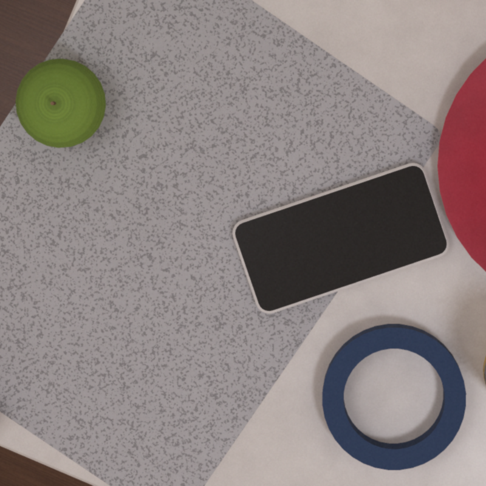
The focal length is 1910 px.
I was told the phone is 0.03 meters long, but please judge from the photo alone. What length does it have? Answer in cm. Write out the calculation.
Depth ≈ 143.3 cm
Edges: (245, 270), (437, 205)
Apparent size = sqrt((437 - 245)^2 + (270 - 205)^2) = 203 px
Actual size = depth * apparent size / focal length = 143.3 * 203 / 1910 = 15.2 cm
